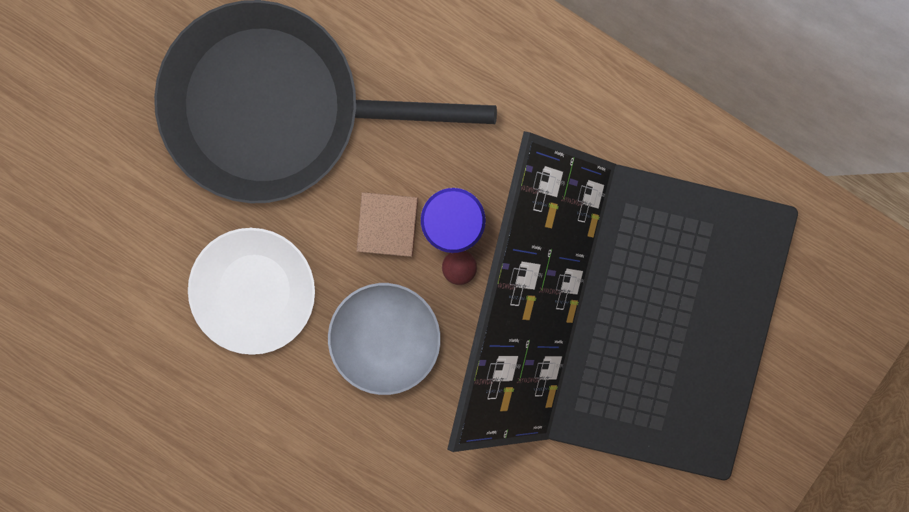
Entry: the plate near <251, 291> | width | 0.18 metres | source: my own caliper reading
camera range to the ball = 1.47 metres
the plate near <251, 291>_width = 0.18 metres
